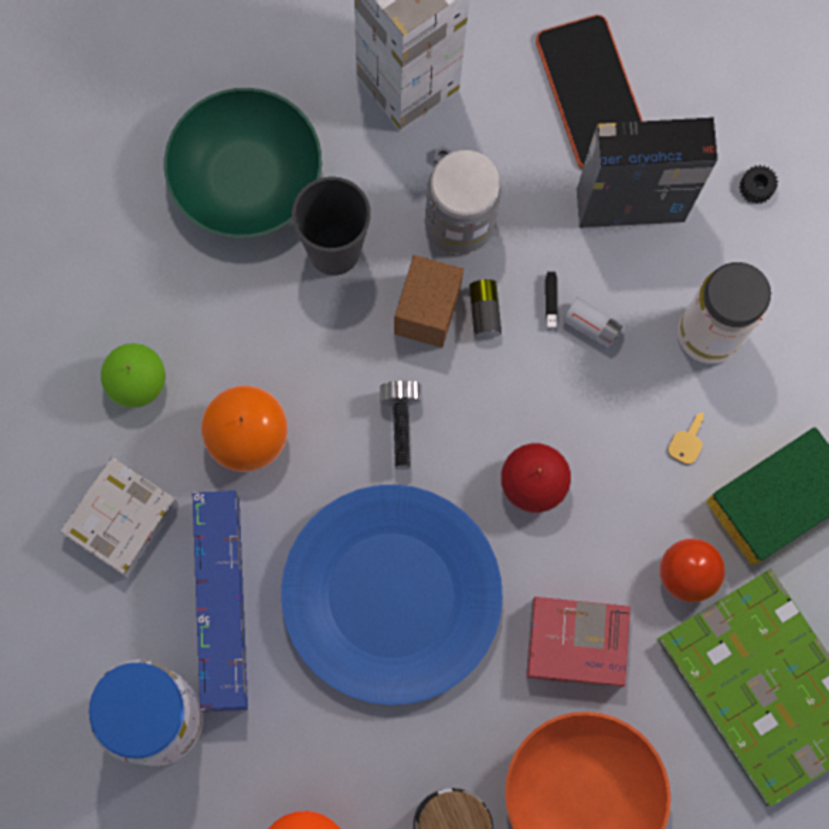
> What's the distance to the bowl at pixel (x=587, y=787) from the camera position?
1.55 m
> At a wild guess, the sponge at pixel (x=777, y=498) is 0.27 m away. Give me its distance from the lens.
1.55 m
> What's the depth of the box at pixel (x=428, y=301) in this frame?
1.59 m
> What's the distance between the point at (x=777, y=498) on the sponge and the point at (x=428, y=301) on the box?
0.36 m
